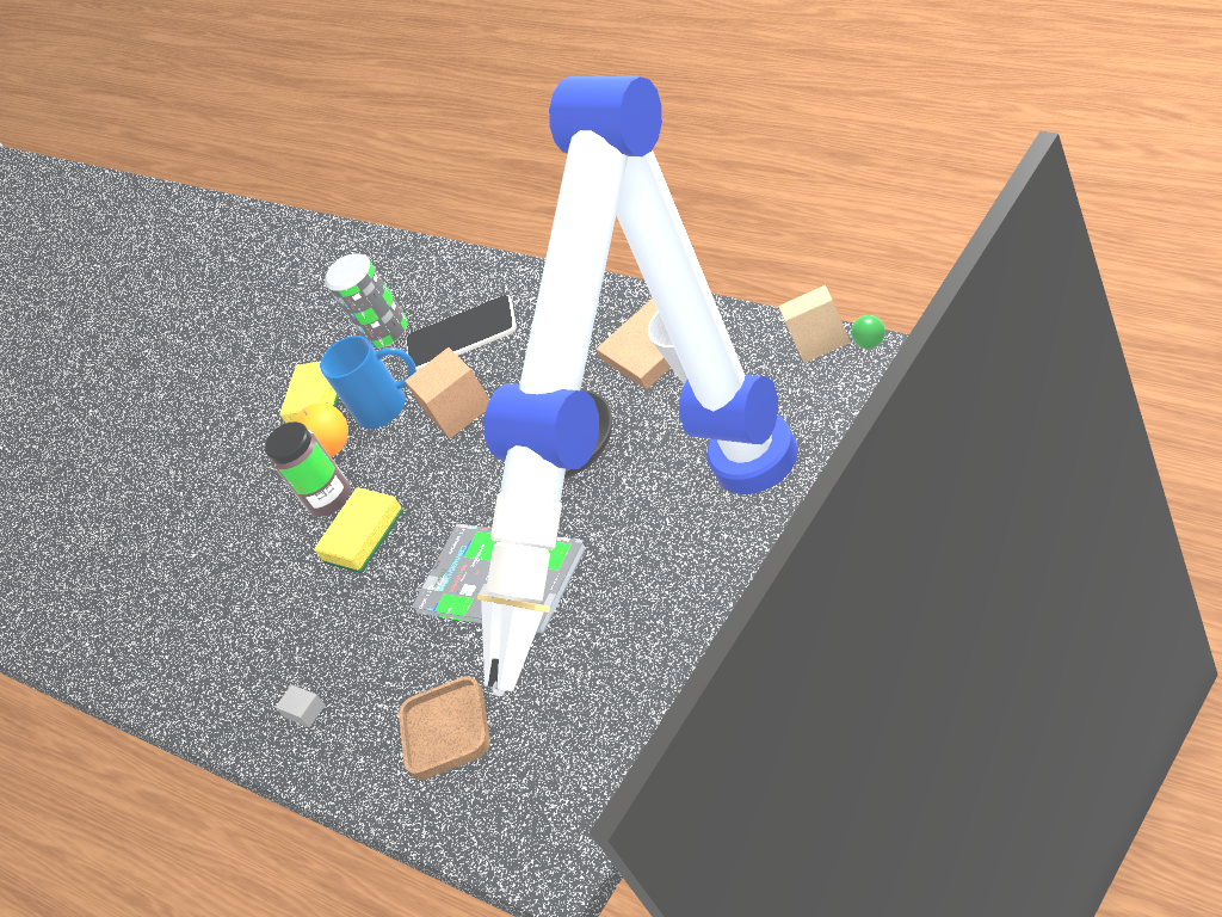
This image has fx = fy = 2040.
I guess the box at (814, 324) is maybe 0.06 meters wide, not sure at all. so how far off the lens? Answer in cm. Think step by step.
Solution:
Real size ≈ 5.7 cm
Edges: (792, 334), (836, 314)
Size in pixels = √((836 − 792)² + (334 − 314)²) = 48 px
Depth = focal length × real size / size in pixels = 2040 × 5.7 / 48 = 242.2 cm
